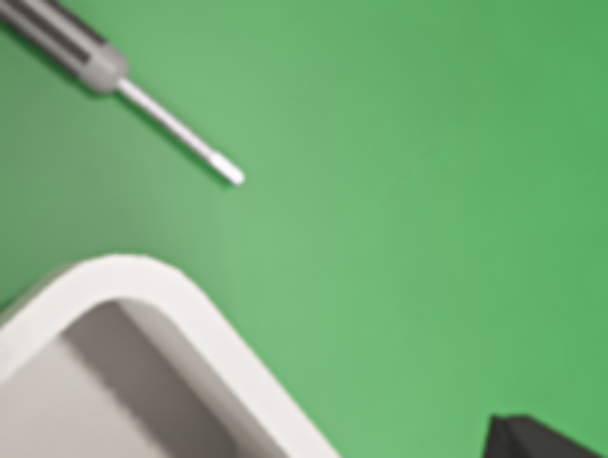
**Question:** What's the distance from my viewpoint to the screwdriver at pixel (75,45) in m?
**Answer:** 0.201 metres

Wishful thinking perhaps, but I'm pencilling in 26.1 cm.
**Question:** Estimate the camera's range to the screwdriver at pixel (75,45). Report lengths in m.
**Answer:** 0.201 metres

